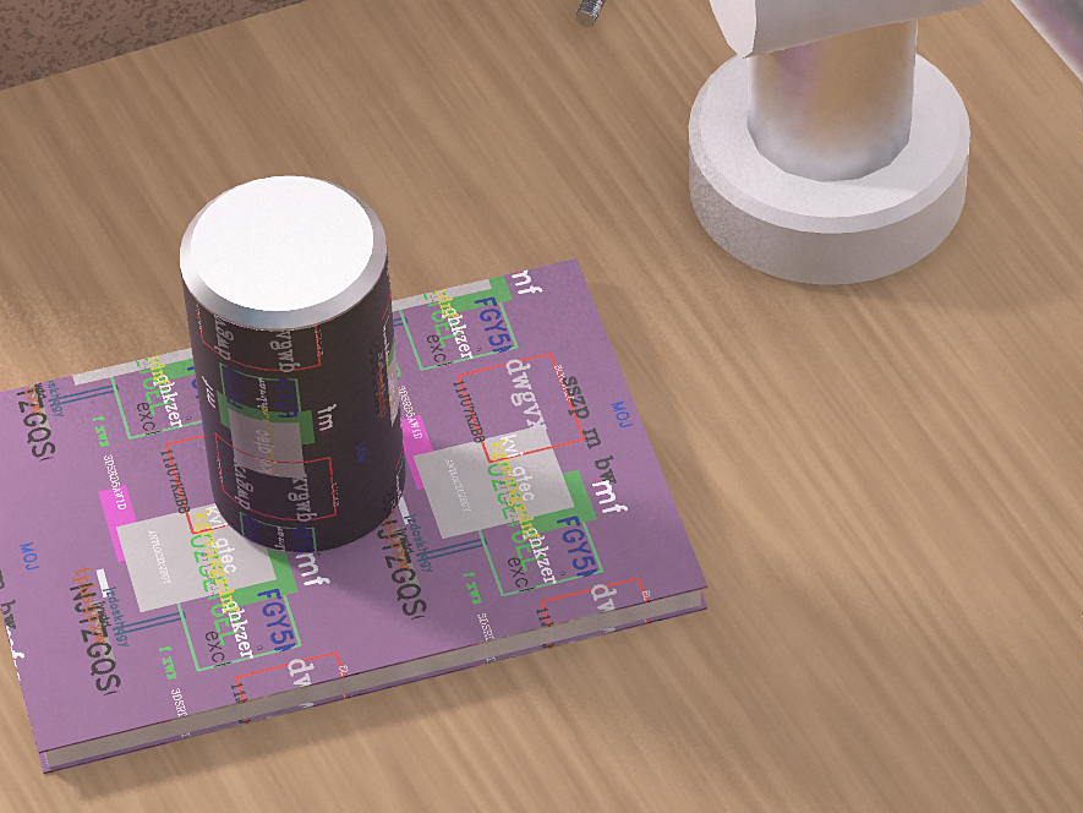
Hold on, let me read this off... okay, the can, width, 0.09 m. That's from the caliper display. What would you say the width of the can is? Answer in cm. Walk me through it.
Physical size ≈ 9.0 cm (given)
Answer: 9.0 cm
